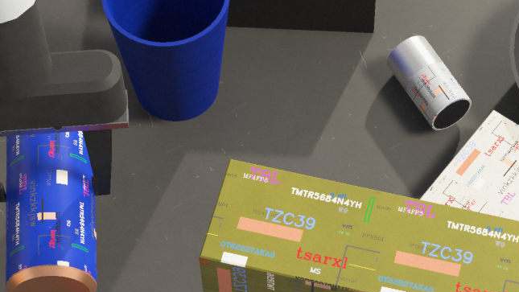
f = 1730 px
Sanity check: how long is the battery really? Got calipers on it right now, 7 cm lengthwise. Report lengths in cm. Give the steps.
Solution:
True span = 7.0 cm (as stated)
Answer: 7.0 cm
